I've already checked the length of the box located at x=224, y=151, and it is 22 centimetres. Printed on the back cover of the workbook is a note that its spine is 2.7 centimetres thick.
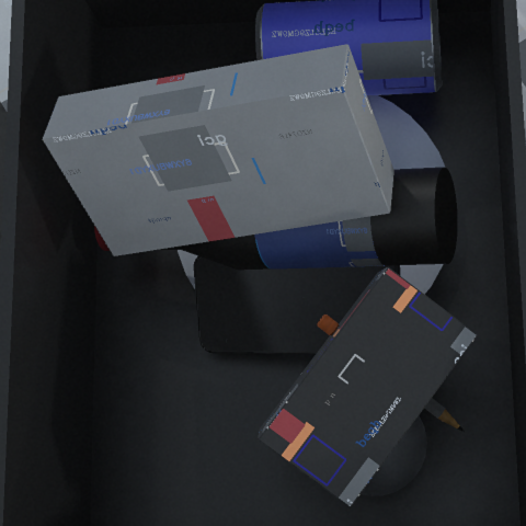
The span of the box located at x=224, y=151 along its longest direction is 22 centimetres.
